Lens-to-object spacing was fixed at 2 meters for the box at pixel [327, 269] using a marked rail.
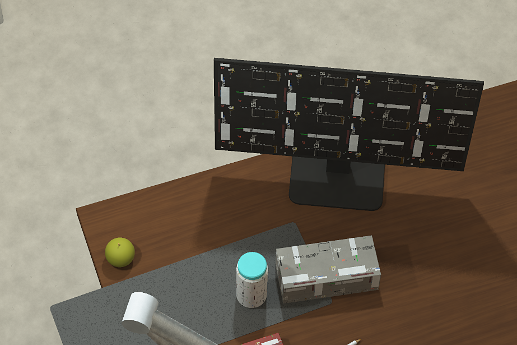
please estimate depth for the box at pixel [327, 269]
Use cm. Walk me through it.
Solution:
Distance ≈ 200.0 cm (your figure)
No estimate is needed, so the answer is 200.0 cm.
